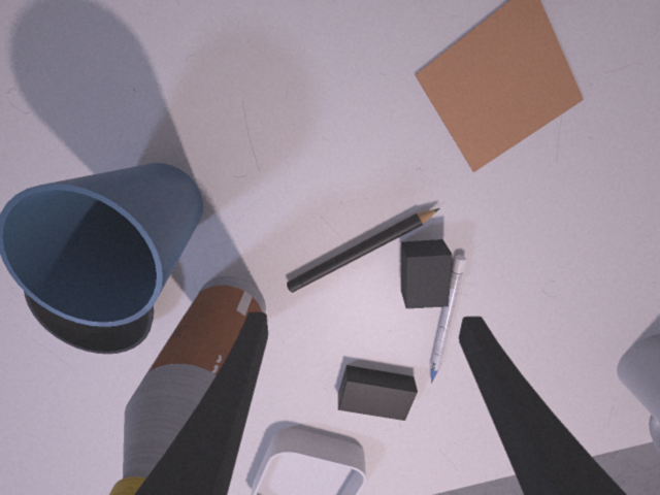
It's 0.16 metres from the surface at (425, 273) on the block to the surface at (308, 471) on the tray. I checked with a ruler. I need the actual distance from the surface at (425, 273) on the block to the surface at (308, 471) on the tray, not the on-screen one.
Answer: 0.16 metres
